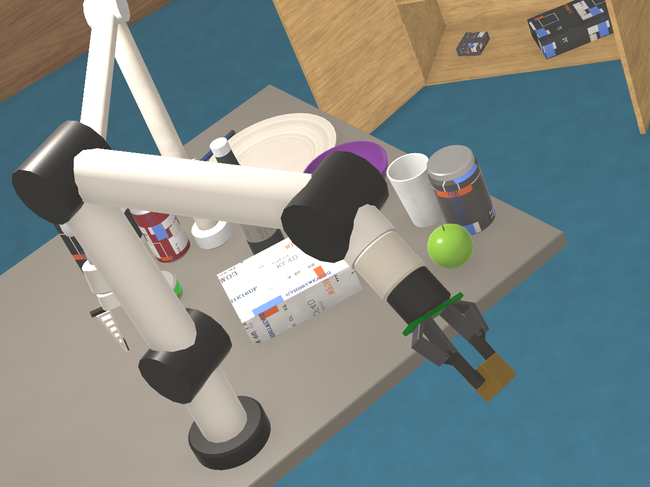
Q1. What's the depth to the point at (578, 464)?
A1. About 2.84 m

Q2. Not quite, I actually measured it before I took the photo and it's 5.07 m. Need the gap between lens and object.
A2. 5.07 m

